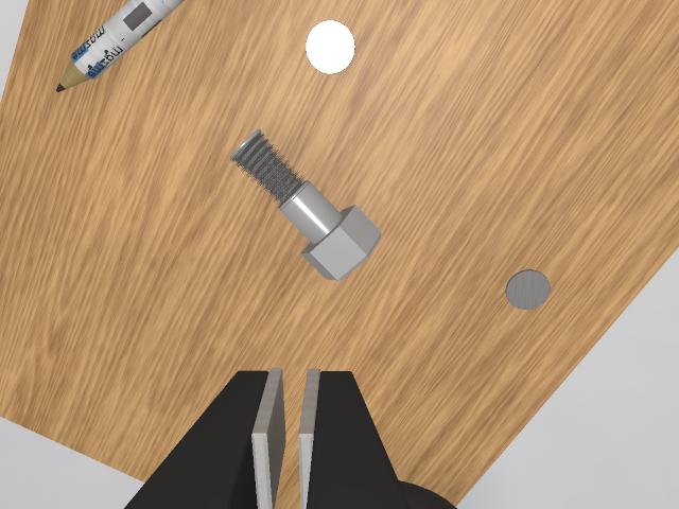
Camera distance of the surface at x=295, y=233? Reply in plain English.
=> In camera coordinates, the surface at x=295, y=233 has a depth of 24.2 cm.
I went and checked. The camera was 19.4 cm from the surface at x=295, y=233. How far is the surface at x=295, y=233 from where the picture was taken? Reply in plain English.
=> The surface at x=295, y=233 is at a depth of 19.4 cm.
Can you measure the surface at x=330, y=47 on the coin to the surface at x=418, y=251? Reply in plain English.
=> The surface at x=330, y=47 on the coin and the surface at x=418, y=251 are 8.4 cm apart.
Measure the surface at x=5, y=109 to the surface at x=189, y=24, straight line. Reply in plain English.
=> A straight line from the surface at x=5, y=109 to the surface at x=189, y=24 would be 8.2 cm long.
